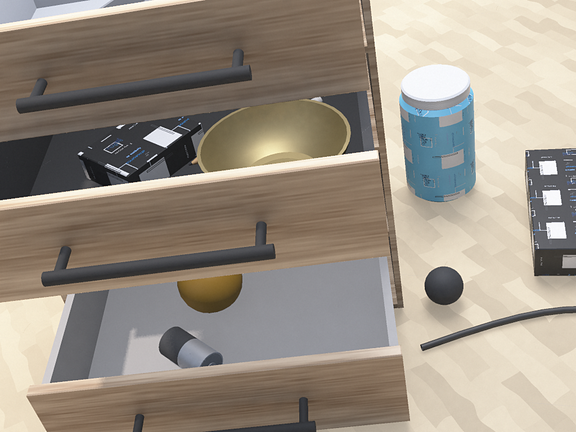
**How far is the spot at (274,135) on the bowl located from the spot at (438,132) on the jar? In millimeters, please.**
248

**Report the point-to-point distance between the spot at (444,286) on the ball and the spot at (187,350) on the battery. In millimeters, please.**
265

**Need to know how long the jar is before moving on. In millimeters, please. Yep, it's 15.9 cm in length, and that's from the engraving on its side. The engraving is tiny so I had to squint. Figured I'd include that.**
159

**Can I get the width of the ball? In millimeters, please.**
38

